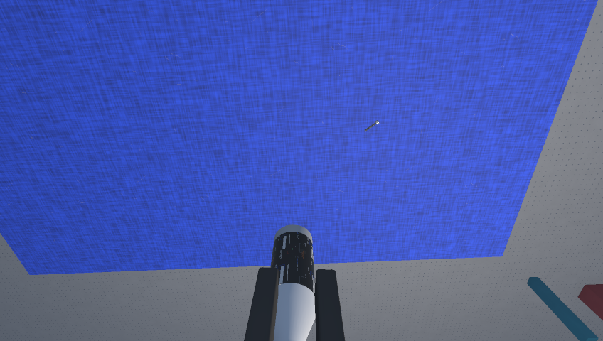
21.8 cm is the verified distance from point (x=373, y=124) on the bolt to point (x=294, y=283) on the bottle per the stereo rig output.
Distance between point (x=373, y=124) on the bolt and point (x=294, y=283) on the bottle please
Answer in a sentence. As the crow flies, point (x=373, y=124) on the bolt to point (x=294, y=283) on the bottle is 21.8 cm.
